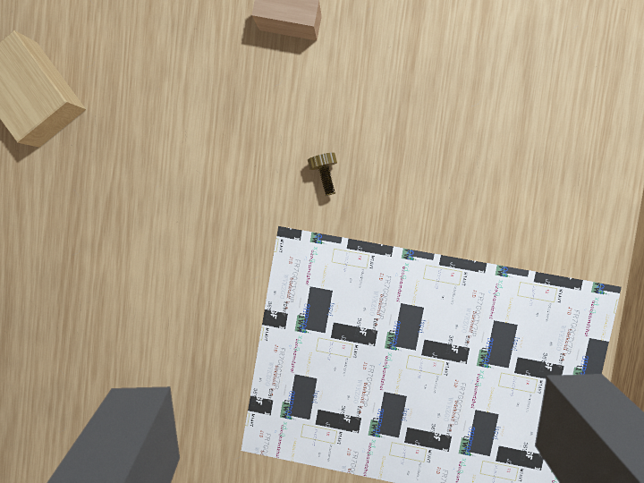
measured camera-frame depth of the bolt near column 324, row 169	0.366m
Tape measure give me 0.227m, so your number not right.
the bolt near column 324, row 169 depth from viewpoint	0.227m
